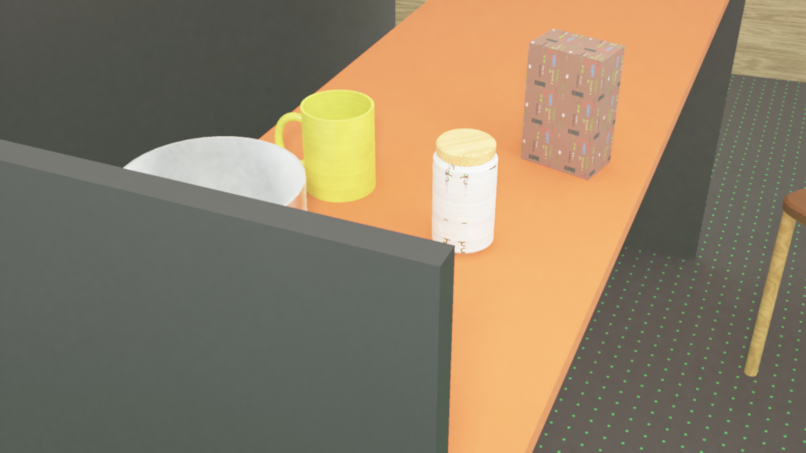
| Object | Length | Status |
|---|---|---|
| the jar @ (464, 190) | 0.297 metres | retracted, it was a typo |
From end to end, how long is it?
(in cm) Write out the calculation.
Distance from the camera ≈ 107.4 cm
Edge pixels: (462, 254), (466, 129)
Size in pixels = √((466 - 462)² + (254 - 129)²) = 125 px
Focal length ≈ 970 px
True size = distance from the camera × size in pixels / focal length = 107.4 × 125 / 970 = 13.8 cm
